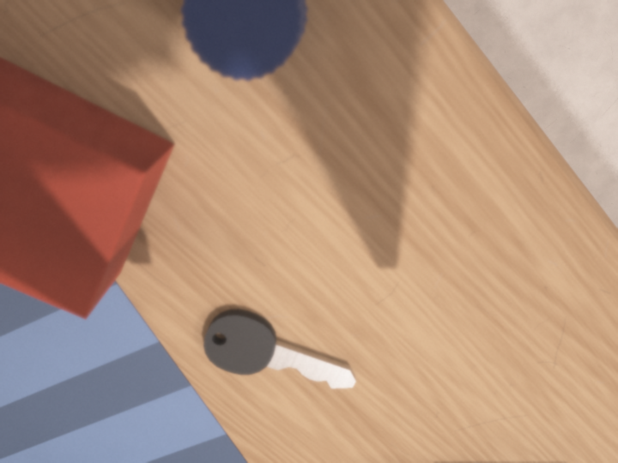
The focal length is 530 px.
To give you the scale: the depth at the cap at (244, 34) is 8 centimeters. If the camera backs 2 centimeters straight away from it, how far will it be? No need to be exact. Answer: That comes to 10 centimeters.
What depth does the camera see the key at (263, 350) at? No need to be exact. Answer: 13 centimeters.
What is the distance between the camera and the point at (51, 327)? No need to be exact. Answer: 13 centimeters from the camera.
